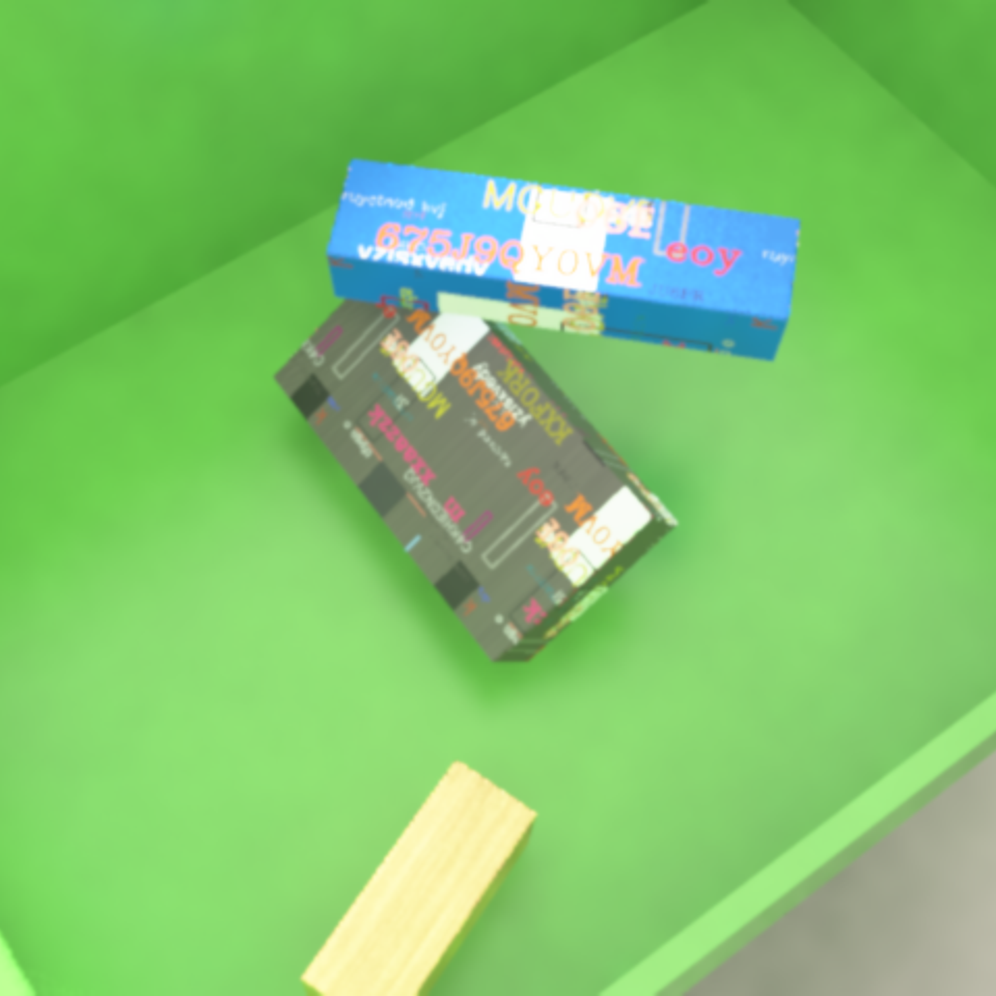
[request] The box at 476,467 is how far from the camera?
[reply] 59.7 centimeters.
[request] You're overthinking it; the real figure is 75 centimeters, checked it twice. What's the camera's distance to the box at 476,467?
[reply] 75 centimeters.
